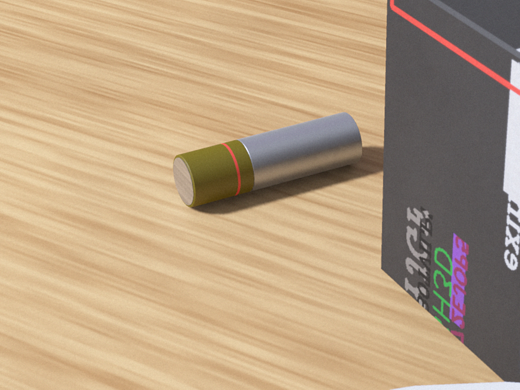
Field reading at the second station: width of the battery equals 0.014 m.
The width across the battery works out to 0.014 m.
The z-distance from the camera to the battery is 0.431 m.
